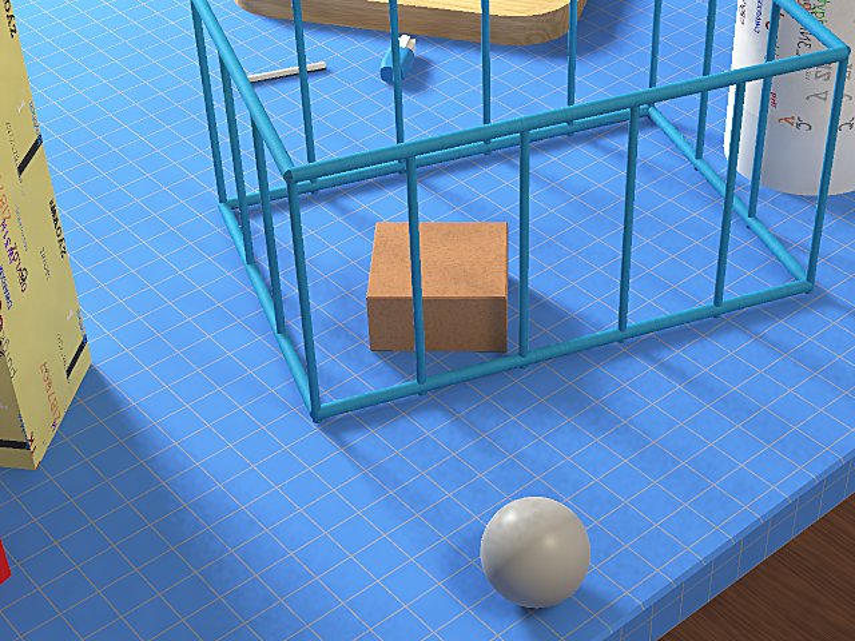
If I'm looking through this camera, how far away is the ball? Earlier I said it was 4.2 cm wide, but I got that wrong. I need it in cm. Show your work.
Real size ≈ 4.1 cm
Edge pixels: (481, 552), (589, 552)
Size in pixels = 589 - 481 = 108 px
Focal length ≈ 1550 px
Depth = focal length × real size / size in pixels = 1550 × 4.1 / 108 = 58.8 cm
